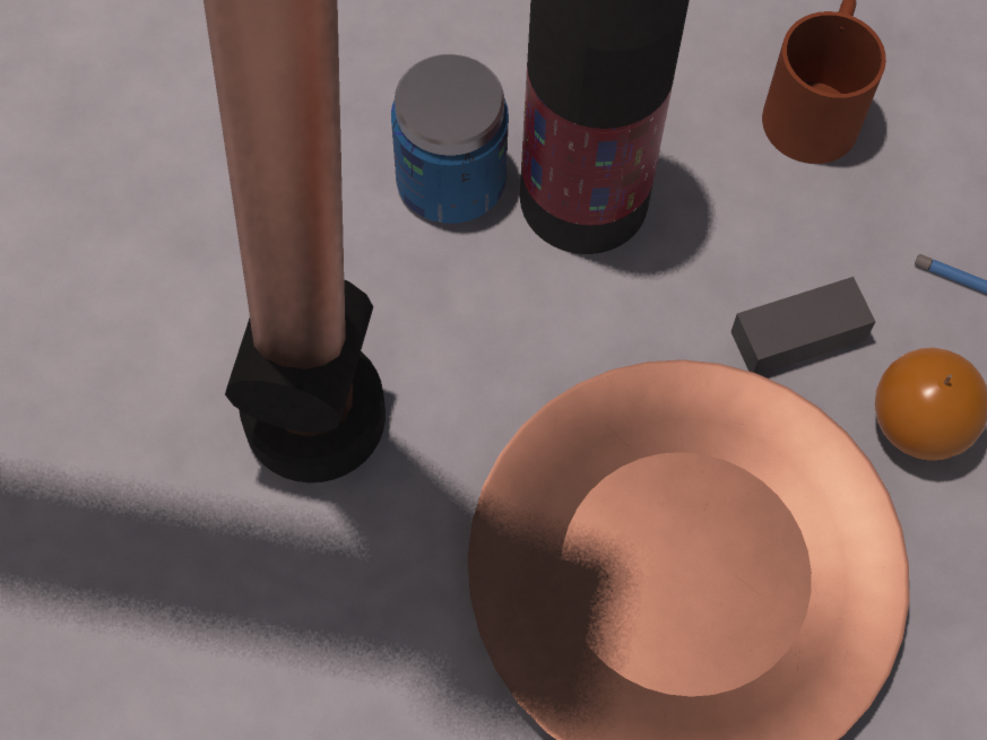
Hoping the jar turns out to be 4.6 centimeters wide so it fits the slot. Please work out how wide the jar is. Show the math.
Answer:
Depth ≈ 102.3 cm
Edge pixels: (392, 138), (507, 138)
Apparent size = 507 − 392 = 115 px
Focal length ≈ 1620 px
True size = depth × apparent size / focal length = 102.3 × 115 / 1620 = 7.3 cm
